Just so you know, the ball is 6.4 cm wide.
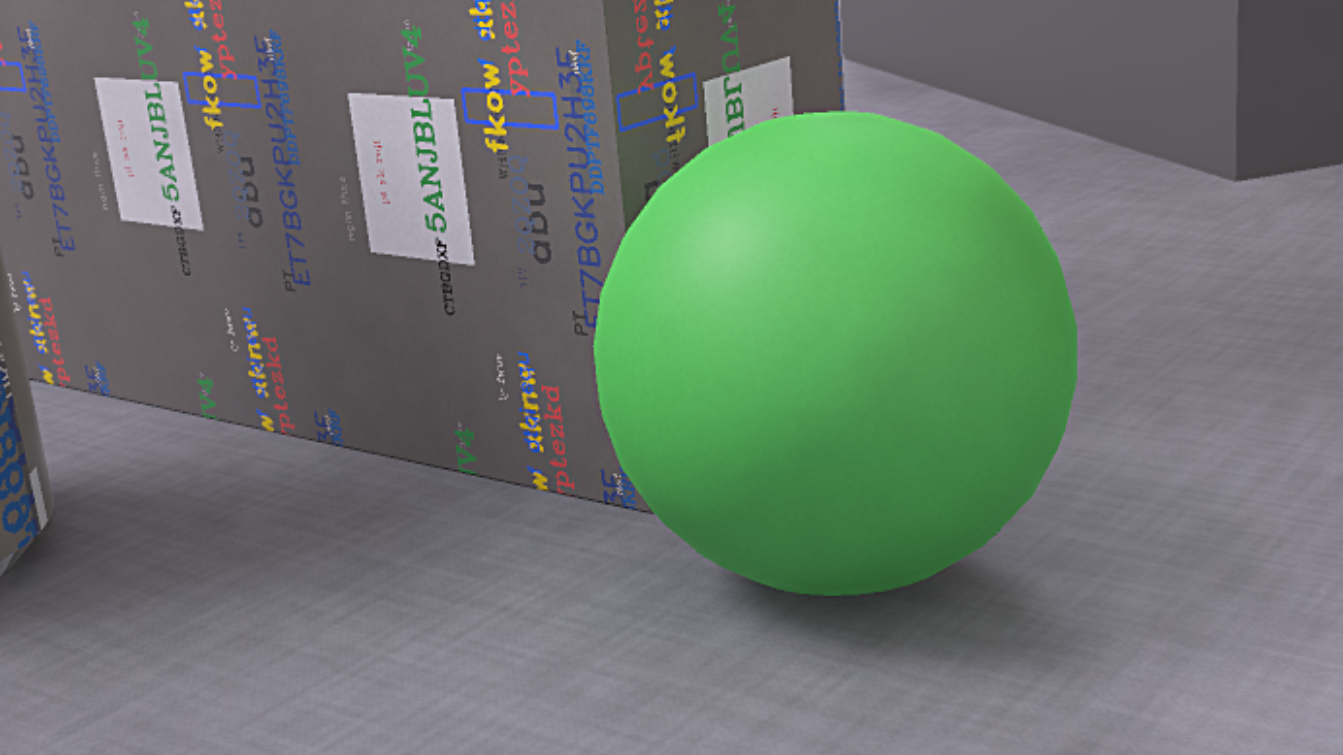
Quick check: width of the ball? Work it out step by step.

True span = 6.4 cm (given)
So the width is 6.4 cm.
